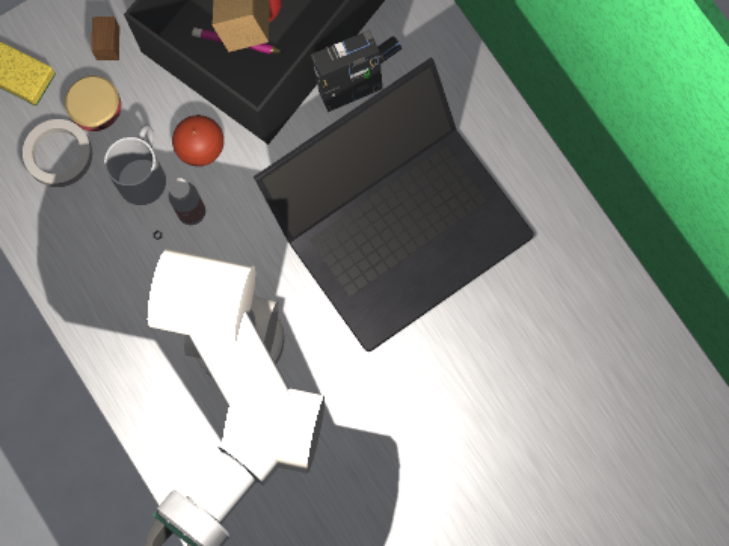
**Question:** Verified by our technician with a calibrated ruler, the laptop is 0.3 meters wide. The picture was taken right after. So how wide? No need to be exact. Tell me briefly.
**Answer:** 0.3 meters wide.

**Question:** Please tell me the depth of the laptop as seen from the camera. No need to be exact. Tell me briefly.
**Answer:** 2.6 meters.

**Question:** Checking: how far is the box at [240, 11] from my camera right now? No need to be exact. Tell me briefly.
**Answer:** 2.5 meters from the camera.

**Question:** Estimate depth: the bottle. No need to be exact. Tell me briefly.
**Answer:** The camera is 2.5 meters from the bottle.

